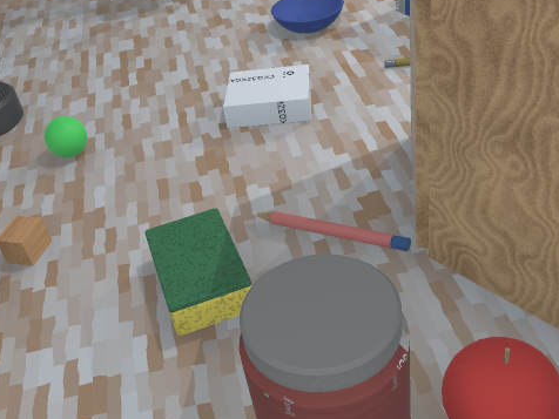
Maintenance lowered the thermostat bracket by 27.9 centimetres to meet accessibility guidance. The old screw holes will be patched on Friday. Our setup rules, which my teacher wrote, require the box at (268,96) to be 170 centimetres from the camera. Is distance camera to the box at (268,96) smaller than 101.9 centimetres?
yes
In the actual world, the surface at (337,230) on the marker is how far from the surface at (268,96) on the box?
20.6 centimetres
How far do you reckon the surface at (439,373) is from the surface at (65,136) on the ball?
43.8 centimetres
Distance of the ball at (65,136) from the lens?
69.1 centimetres
